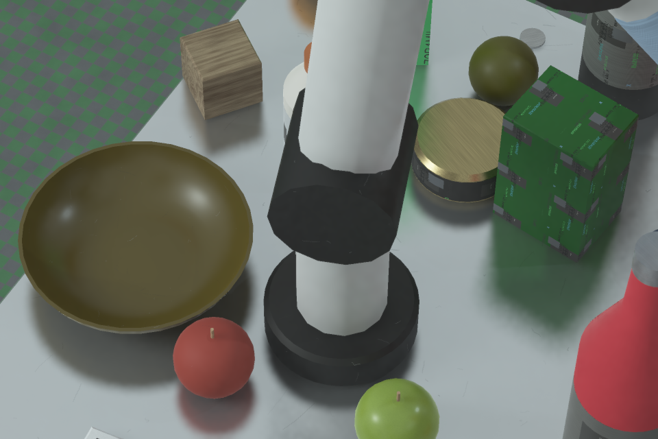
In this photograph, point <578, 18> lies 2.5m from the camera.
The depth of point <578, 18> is 2.5m.
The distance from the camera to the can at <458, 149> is 1.41m.
